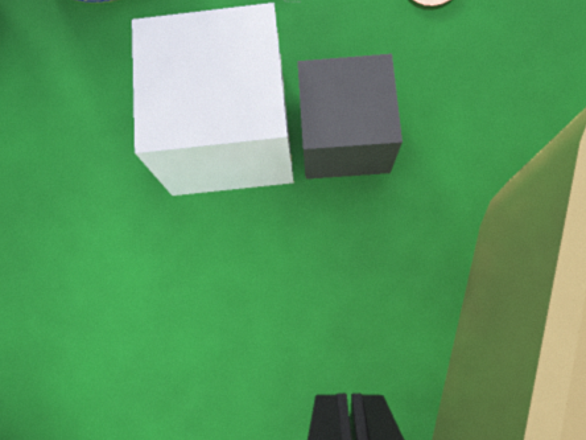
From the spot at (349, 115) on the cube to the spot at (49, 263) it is 11.7 cm.
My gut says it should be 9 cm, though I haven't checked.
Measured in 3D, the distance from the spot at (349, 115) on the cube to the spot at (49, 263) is 11.7 cm.
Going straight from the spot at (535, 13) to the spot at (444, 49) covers 3.7 cm.
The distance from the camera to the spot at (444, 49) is 21.5 cm.
